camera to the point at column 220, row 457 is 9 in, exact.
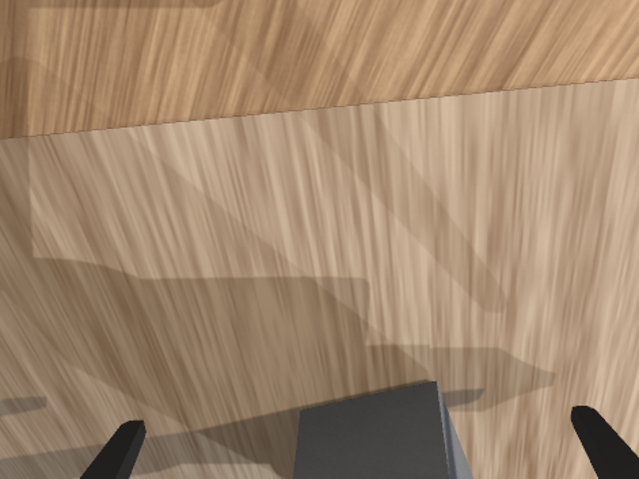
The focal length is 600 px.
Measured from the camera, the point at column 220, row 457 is 9 in away.
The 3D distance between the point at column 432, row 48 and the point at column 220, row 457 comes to 7 in.
